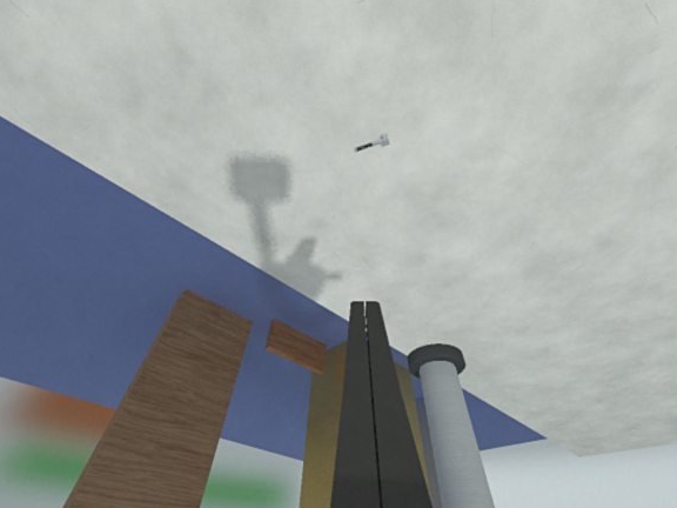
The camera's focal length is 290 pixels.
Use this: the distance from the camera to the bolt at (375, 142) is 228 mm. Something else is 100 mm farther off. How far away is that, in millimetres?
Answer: 328 mm.
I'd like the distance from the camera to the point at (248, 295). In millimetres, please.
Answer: 1793 mm.
